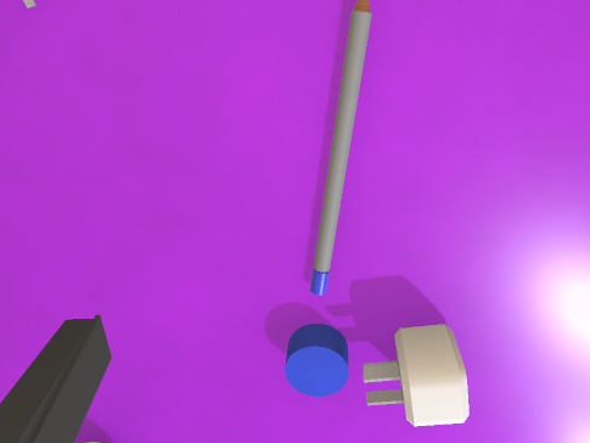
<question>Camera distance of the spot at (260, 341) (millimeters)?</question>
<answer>The camera is 240 millimeters from the spot at (260, 341).</answer>
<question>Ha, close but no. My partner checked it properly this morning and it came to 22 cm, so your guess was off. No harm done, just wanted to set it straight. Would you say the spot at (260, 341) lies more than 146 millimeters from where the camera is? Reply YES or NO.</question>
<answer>YES</answer>
